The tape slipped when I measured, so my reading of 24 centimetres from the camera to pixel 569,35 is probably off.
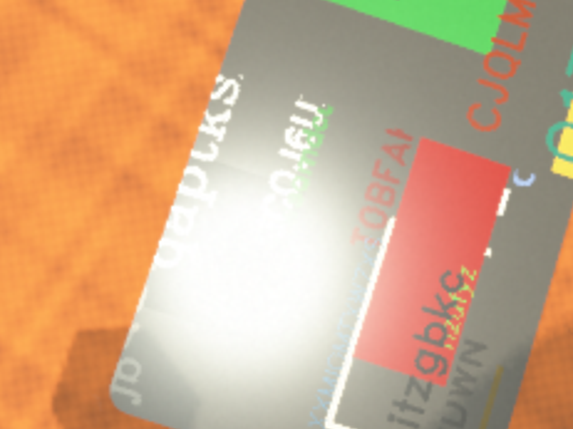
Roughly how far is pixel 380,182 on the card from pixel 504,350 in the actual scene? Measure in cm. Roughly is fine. 3
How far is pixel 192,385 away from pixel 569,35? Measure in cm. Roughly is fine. 7
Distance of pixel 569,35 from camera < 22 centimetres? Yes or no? Yes.
